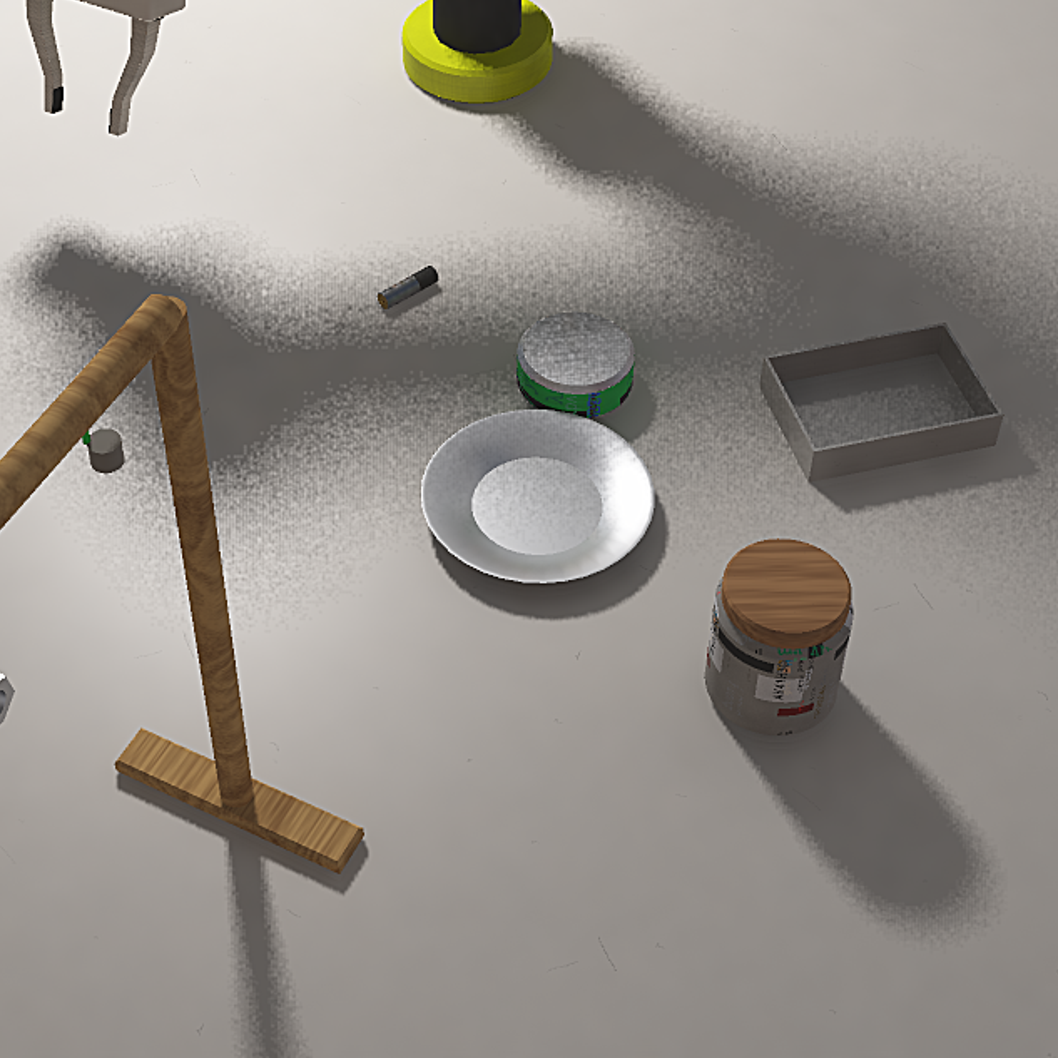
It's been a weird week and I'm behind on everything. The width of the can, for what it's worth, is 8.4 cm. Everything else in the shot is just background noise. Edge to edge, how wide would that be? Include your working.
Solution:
Actual size ~ 8.4 cm (your figure)
So the width is 8.4 cm.
